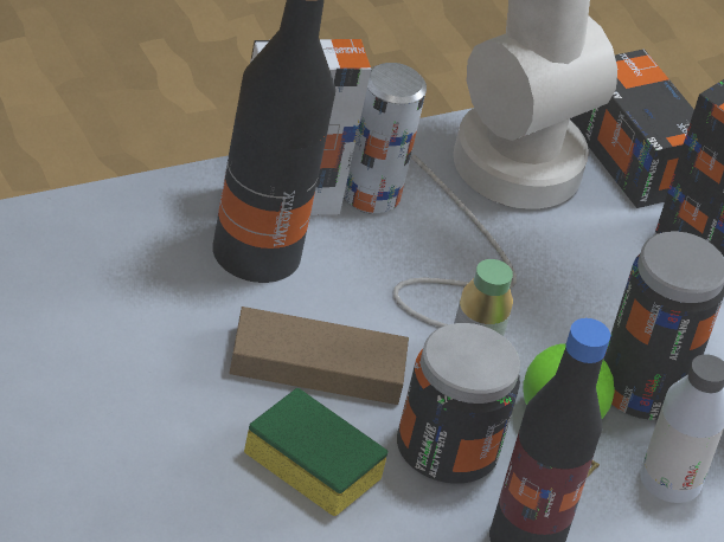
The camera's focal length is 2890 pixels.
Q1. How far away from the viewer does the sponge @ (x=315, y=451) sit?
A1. Estimated at 7.4 ft.

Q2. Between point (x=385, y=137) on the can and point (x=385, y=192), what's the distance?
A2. 0.2 ft

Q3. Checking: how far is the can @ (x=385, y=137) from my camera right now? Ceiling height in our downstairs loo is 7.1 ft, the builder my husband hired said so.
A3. About 8 ft.

